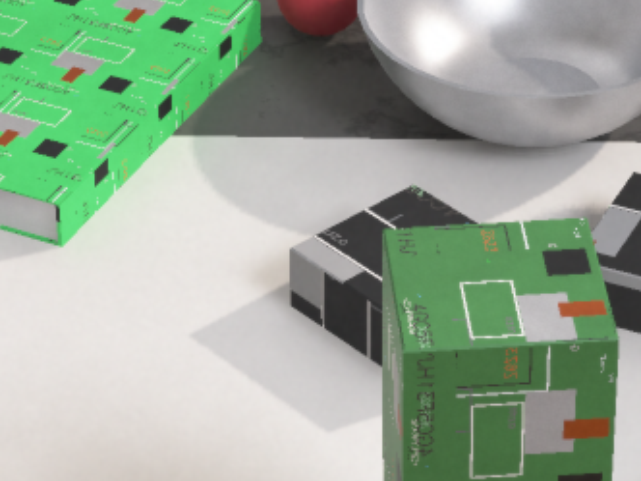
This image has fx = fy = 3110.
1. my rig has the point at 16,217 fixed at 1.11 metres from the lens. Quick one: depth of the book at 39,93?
1.15 metres
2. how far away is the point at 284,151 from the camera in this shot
1.15 metres
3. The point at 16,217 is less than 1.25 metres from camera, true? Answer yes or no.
yes
